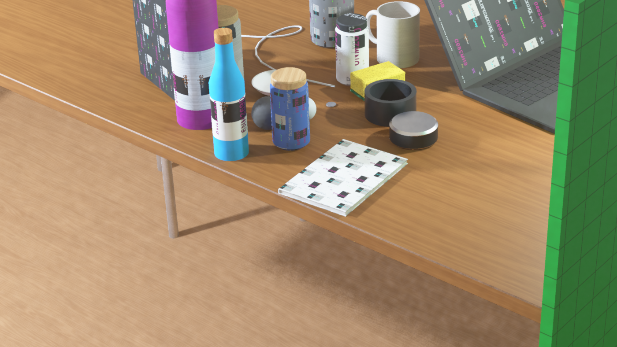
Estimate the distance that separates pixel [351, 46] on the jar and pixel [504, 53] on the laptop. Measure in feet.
1 foot
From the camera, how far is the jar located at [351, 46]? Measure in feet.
7.9 feet
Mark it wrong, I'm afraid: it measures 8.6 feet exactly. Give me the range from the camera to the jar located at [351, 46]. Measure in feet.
8.6 feet
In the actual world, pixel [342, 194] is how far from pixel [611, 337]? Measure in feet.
1.7 feet
